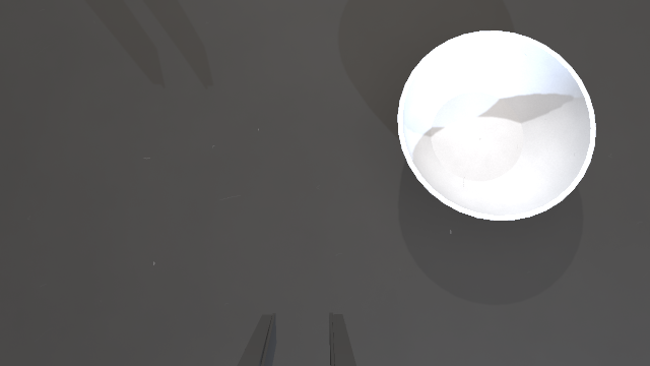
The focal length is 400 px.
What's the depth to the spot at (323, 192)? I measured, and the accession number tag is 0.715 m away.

0.272 m.

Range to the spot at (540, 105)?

0.263 m.

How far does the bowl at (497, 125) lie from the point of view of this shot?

0.271 m.

